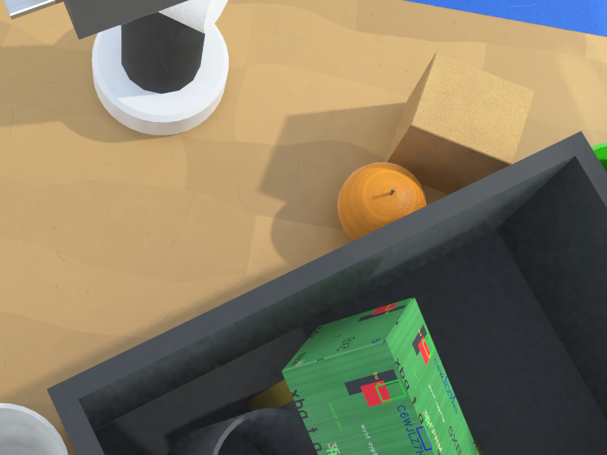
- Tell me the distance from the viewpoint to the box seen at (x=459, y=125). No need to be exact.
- 32 inches
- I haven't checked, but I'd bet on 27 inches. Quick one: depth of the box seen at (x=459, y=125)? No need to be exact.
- 32 inches
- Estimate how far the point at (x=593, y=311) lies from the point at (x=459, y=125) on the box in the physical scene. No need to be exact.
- 7 inches
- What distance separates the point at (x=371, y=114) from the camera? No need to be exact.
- 36 inches
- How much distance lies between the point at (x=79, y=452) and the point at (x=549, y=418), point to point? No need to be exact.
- 15 inches
